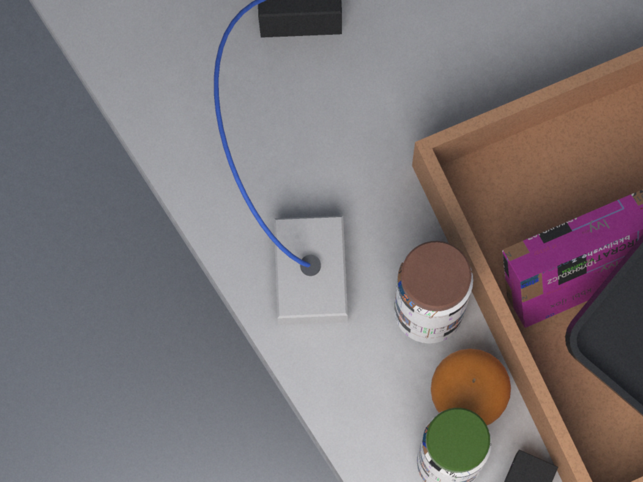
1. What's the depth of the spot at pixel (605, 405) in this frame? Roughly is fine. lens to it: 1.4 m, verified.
1.4 m.
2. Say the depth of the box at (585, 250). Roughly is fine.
Roughly 1.4 m.
